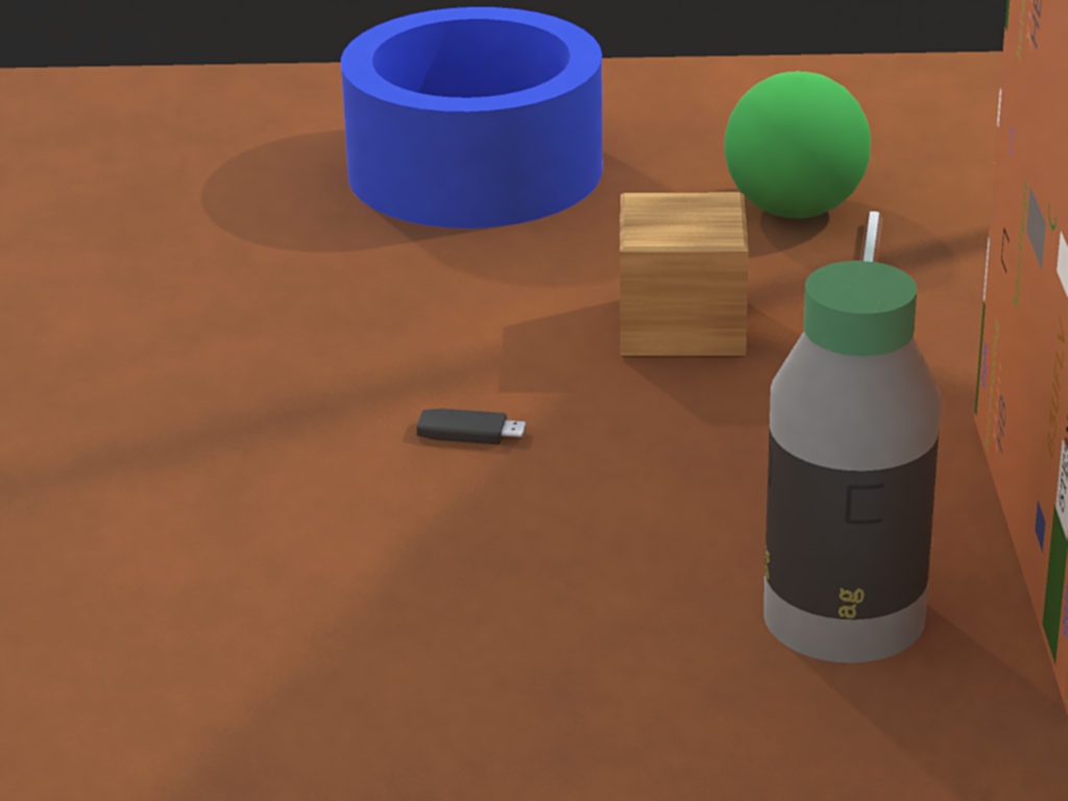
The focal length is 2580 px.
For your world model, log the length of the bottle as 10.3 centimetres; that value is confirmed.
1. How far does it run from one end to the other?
10.3 centimetres
